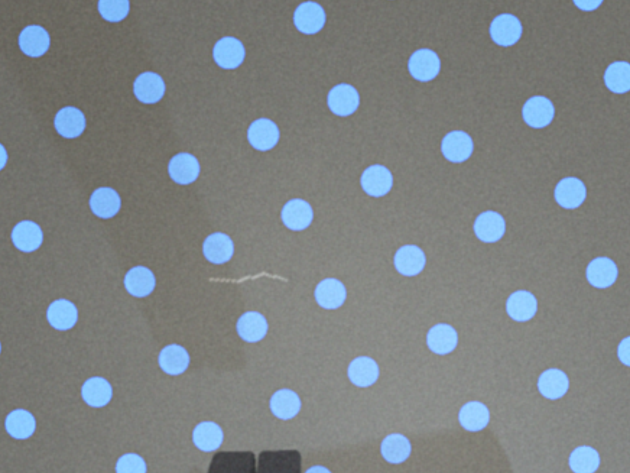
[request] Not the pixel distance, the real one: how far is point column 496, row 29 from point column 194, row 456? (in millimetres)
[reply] About 138mm.
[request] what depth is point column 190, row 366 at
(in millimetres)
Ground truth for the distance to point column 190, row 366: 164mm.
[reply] 164mm.
